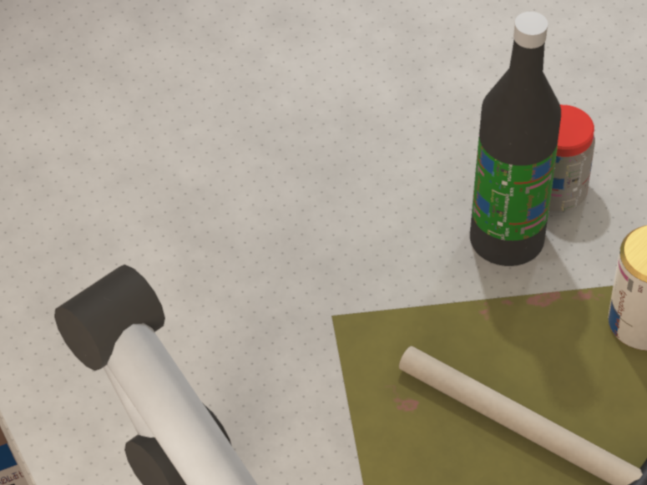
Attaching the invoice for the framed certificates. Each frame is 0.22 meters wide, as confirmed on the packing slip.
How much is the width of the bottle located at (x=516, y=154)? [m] approximately 0.07 meters
